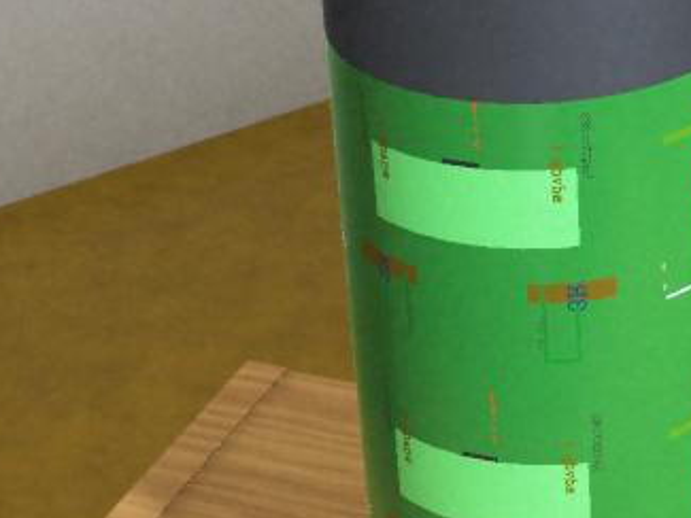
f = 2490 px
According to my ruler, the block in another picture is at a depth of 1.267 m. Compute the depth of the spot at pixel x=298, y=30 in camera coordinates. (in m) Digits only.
3.914

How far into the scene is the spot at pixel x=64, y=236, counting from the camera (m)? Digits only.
3.663

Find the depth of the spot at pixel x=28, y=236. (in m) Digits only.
3.672

